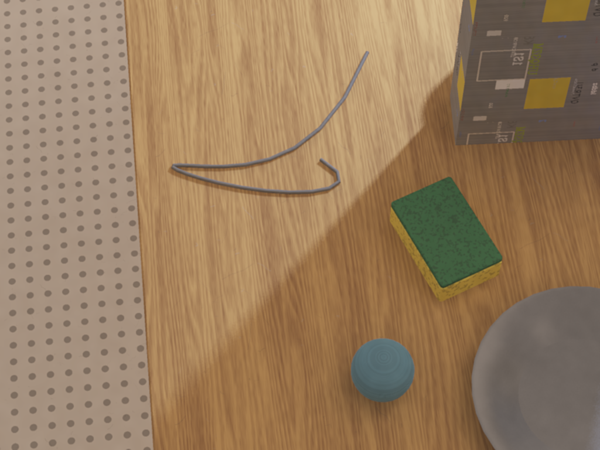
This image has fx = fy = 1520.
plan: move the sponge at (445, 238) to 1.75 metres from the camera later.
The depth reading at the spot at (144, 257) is 1.44 metres.
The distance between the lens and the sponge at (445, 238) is 1.41 metres.
